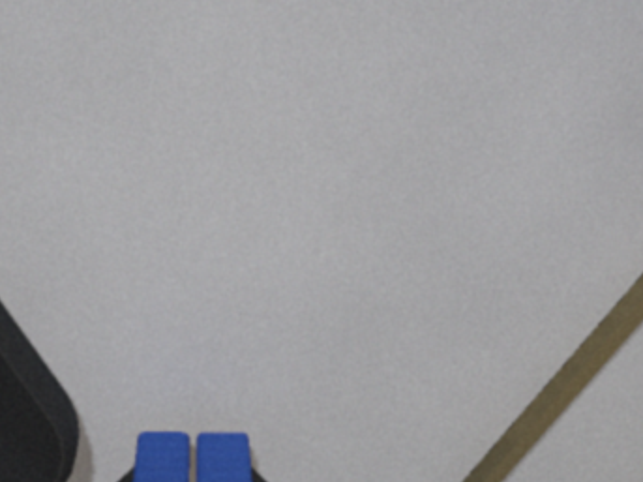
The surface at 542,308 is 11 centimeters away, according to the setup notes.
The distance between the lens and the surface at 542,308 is 11 centimeters.
